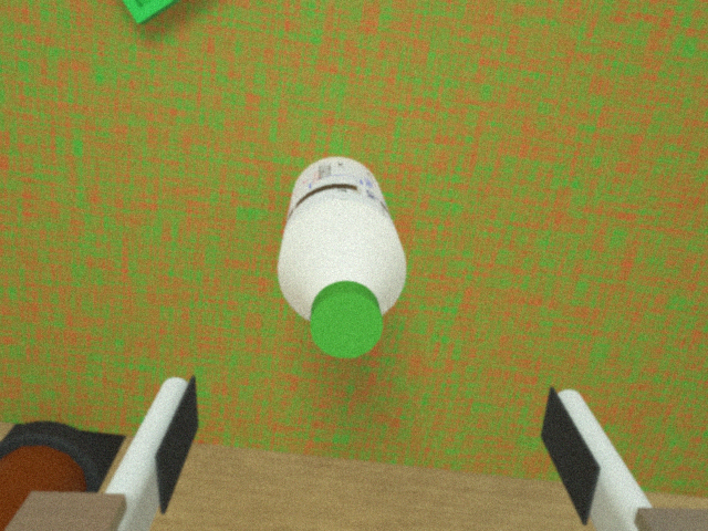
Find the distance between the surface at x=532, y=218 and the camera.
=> Somewhere near 438 millimetres.
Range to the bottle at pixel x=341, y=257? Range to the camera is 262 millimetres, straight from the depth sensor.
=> 262 millimetres from the camera.
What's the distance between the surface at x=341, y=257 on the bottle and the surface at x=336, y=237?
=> I get 13 millimetres.
